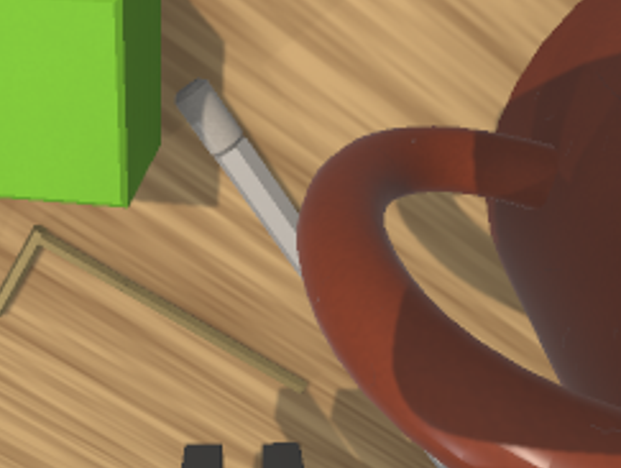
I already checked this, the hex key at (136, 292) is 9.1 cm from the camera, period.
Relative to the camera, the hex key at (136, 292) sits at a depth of 9.1 cm.
